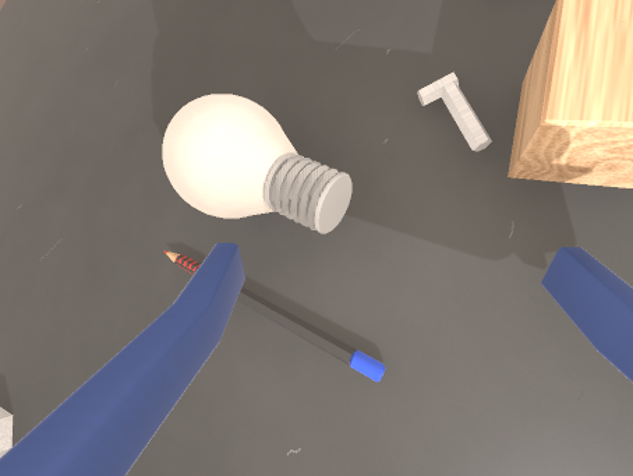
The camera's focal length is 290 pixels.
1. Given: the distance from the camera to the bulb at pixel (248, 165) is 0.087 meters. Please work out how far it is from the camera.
0.087 meters
